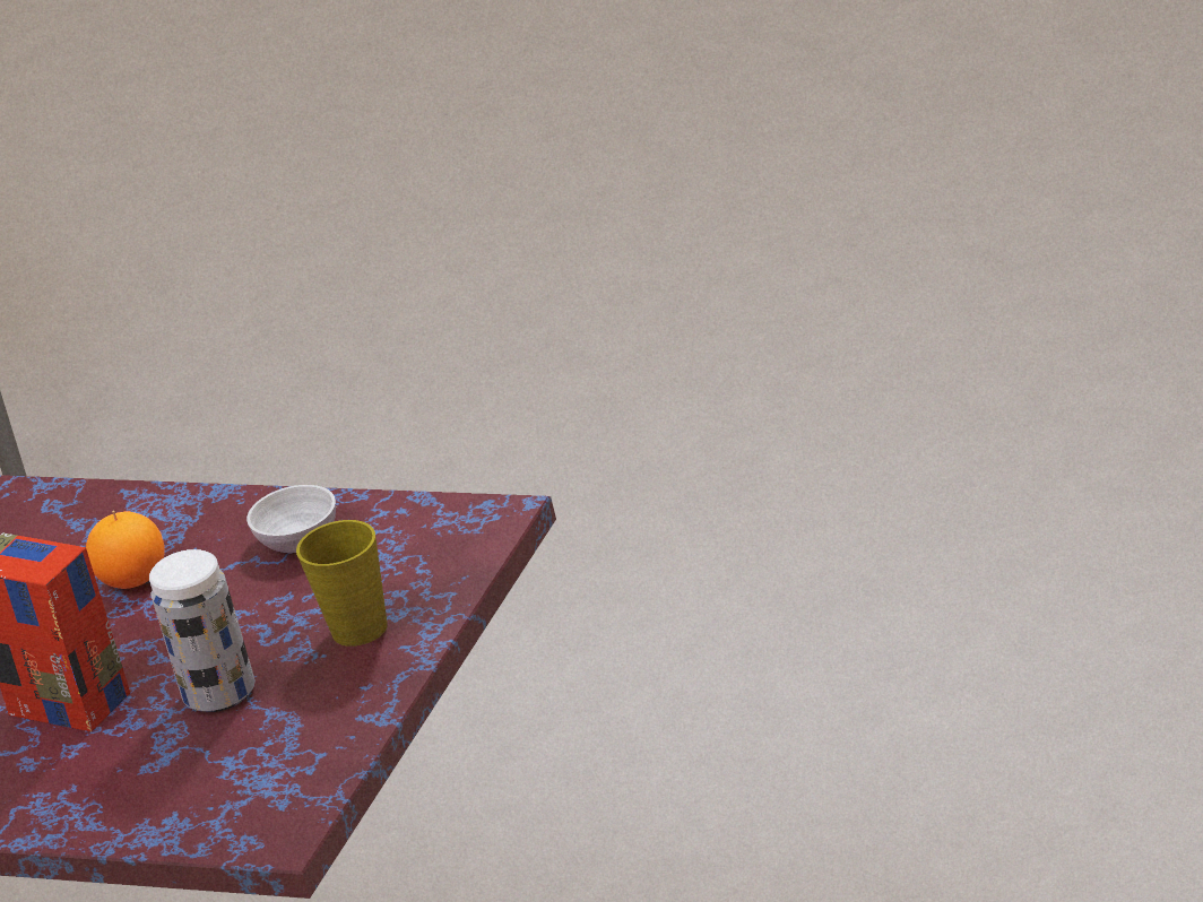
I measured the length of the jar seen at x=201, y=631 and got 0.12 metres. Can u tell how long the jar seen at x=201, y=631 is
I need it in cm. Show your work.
Real size = 12.0 cm (given)
No estimate is needed, so the answer is 12.0 cm.
